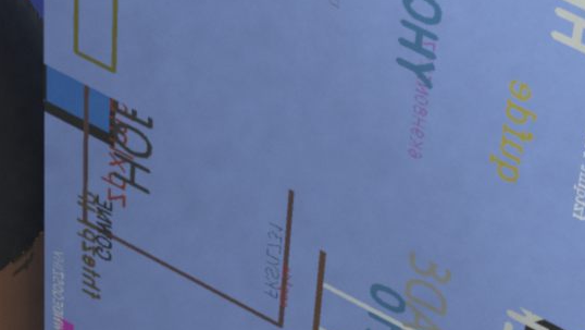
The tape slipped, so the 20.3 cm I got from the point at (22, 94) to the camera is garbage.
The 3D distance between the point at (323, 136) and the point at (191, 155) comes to 2.1 cm.
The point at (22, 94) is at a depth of 33.9 cm.
